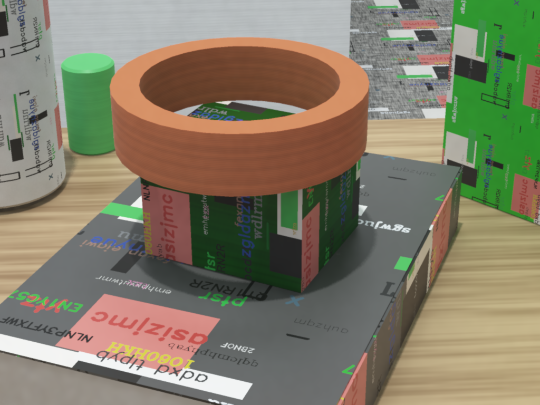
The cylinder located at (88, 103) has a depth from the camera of 58 cm.
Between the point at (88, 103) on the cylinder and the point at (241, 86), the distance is 15 cm.
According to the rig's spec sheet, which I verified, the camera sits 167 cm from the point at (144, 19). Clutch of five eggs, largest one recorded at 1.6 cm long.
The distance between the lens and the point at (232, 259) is 43 cm.
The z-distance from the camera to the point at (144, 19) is 167 cm.
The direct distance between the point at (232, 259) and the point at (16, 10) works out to 17 cm.
